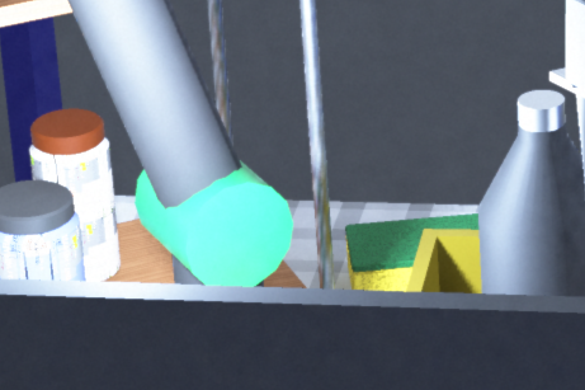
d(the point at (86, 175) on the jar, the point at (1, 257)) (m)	0.12
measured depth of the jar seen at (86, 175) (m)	2.78
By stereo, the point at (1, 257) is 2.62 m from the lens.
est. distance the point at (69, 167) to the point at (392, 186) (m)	2.18
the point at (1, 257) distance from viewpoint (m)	2.62
